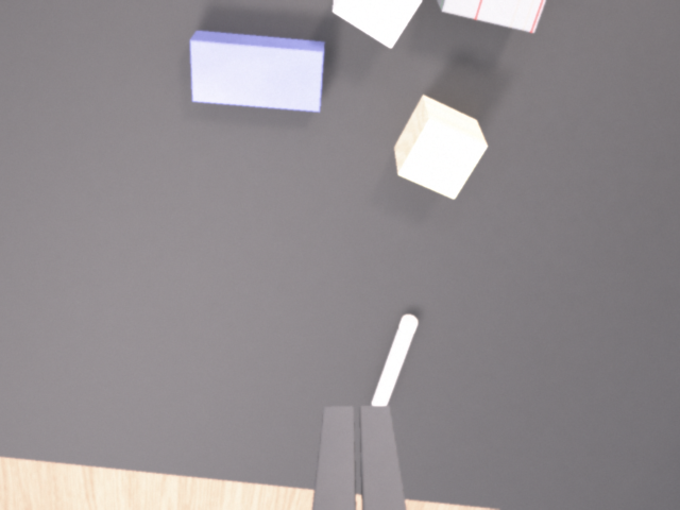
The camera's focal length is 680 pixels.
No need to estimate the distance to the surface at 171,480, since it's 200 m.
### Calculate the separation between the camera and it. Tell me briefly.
That 200 m doesn't fit this picture. I'd estimate 197 cm.

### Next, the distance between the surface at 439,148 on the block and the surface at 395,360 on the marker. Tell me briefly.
roughly 19 cm

